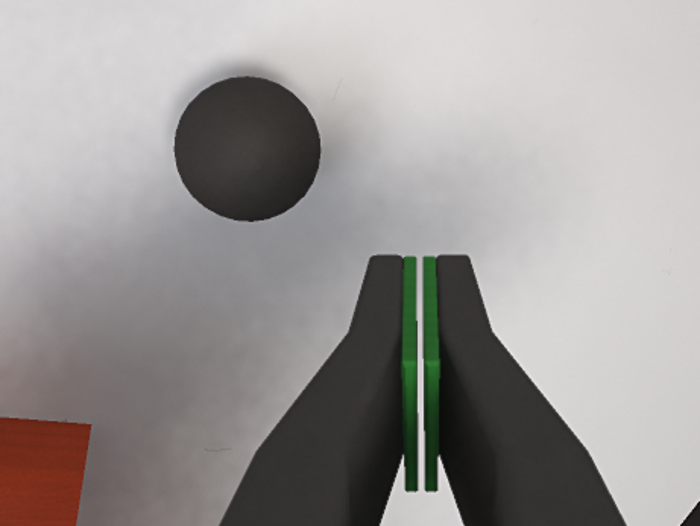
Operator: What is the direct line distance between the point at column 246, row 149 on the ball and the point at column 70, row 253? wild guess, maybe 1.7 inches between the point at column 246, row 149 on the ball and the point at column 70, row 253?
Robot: About 2.2 inches apart.
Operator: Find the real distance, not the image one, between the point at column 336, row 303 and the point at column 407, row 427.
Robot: Looks like 4.2 inches.
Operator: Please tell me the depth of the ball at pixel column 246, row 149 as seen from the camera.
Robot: Close to 6.1 inches.
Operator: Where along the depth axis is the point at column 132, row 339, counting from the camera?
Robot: The point at column 132, row 339 sits about 7.7 inches away.
